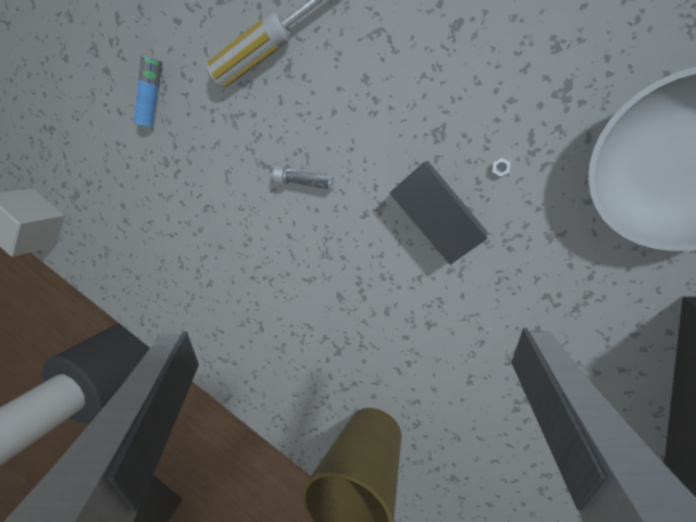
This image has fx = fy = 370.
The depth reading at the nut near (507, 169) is 9 inches.
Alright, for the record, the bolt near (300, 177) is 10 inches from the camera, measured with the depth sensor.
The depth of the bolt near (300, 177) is 10 inches.
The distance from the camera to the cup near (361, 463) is 9.7 inches.
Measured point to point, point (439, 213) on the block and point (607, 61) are 4.4 inches apart.
